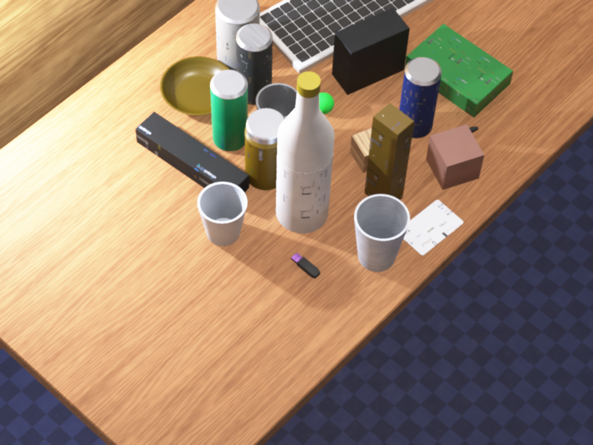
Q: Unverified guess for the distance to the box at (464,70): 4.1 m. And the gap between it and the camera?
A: 2.18 m
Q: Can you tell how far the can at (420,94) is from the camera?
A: 2.06 m
